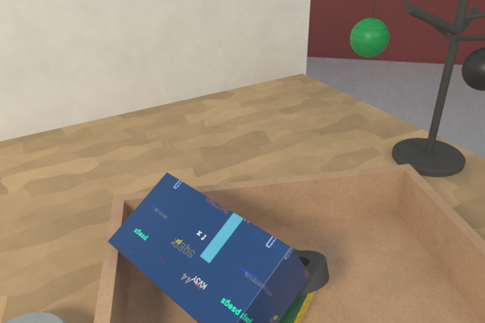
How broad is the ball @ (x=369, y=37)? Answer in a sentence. The ball @ (x=369, y=37) has a width of 65 mm.
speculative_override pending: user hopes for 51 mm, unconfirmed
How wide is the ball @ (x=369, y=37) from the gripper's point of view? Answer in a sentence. The width across the ball @ (x=369, y=37) works out to 65 mm.
